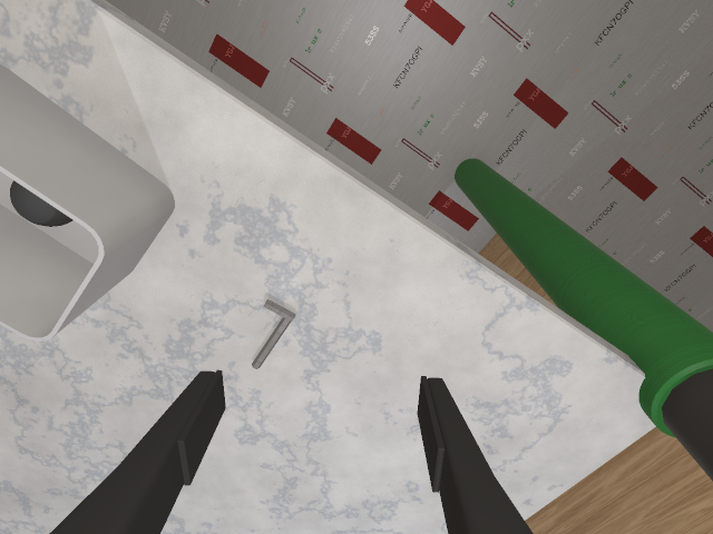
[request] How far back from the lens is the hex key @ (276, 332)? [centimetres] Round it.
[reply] About 33 cm from the camera.
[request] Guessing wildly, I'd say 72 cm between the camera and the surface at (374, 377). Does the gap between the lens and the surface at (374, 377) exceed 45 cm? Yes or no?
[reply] no
